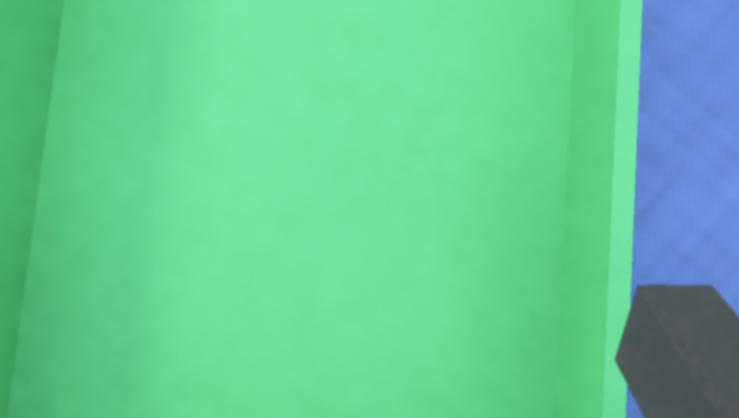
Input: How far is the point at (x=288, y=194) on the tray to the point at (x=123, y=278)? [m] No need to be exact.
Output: 0.06
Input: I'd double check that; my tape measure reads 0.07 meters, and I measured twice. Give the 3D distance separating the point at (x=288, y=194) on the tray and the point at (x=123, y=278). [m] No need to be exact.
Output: 0.07
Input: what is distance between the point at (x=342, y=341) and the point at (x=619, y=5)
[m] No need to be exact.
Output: 0.15
